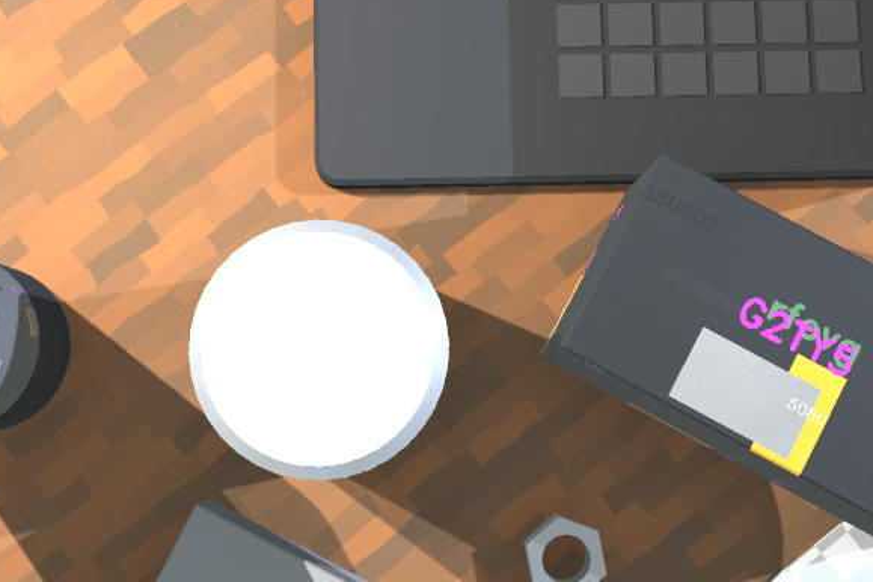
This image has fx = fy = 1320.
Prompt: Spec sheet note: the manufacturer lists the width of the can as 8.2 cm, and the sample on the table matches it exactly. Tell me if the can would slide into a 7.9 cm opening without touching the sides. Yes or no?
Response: No.

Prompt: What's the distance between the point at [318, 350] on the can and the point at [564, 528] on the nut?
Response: It comes to 15.3 cm.

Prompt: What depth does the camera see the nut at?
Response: The depth is 51.4 cm.

